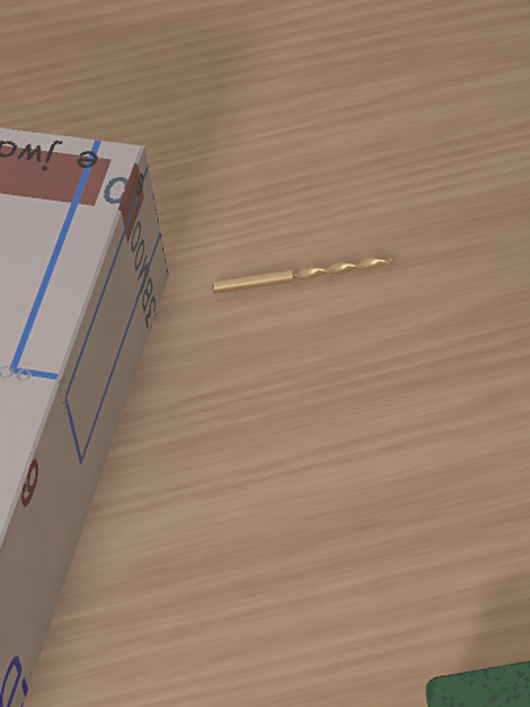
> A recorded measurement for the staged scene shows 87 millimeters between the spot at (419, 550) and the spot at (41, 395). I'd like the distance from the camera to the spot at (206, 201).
650 millimeters
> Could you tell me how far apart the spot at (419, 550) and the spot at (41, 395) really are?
87 millimeters
